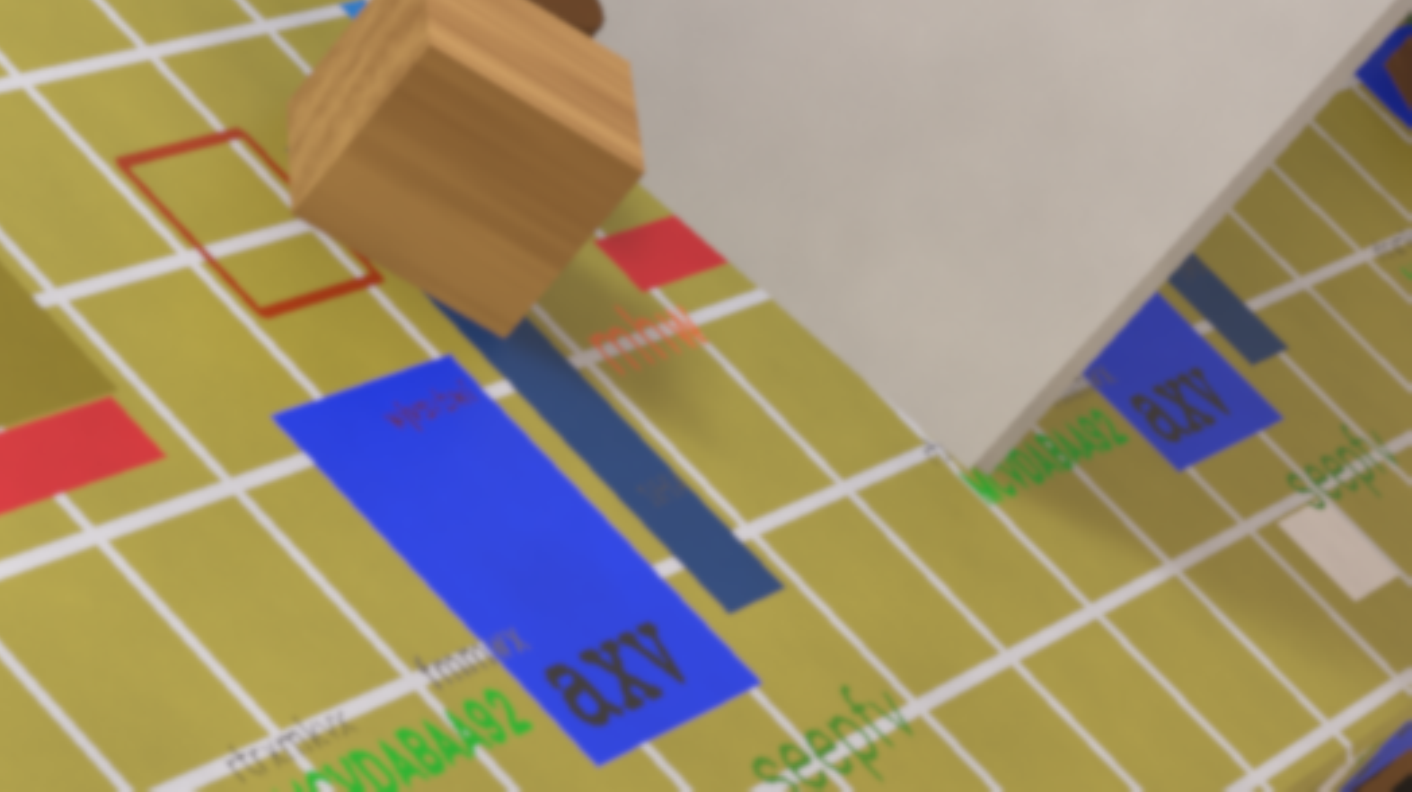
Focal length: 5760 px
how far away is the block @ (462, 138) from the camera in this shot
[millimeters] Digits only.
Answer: 974
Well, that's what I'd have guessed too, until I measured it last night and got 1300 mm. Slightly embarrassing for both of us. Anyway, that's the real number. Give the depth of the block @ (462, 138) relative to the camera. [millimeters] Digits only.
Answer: 1300
